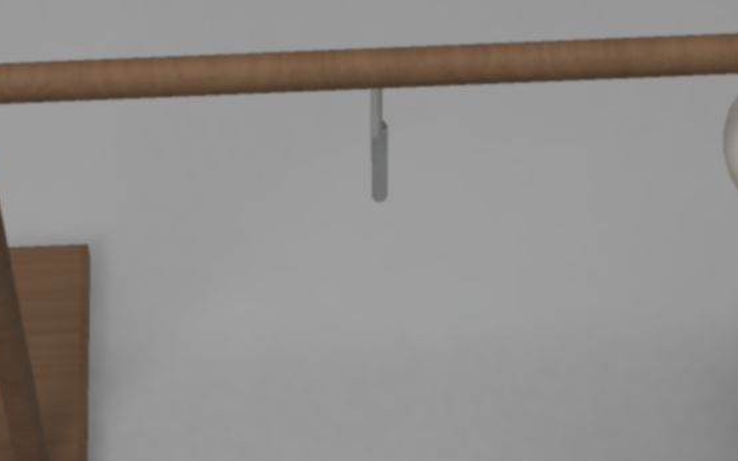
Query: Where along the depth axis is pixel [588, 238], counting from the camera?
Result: 85.8 cm.
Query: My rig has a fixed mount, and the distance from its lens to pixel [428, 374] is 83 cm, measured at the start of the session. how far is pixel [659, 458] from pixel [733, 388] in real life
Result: 3.4 cm.
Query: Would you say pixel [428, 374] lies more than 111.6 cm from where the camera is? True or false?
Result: False.
